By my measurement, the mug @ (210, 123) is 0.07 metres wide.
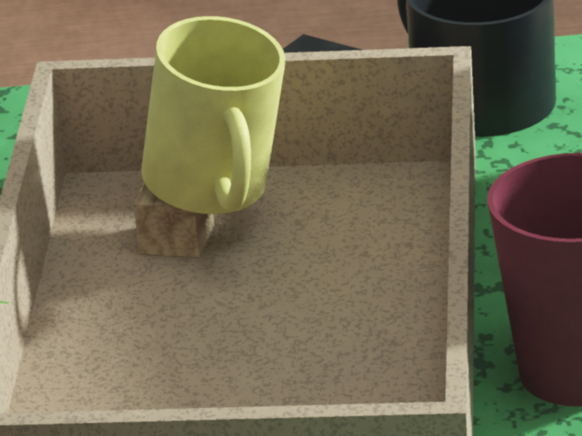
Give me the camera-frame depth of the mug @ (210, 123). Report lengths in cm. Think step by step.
Actual span ≈ 7.0 cm (given)
Edge pixels: (148, 107), (275, 123)
Span in the image = √((275 - 148)² + (123 - 107)²) = 128 px
Focal length ≈ 2940 px
Depth = focal length · actual span / span in the image = 2940 · 7.0 / 128 = 160.8 cm
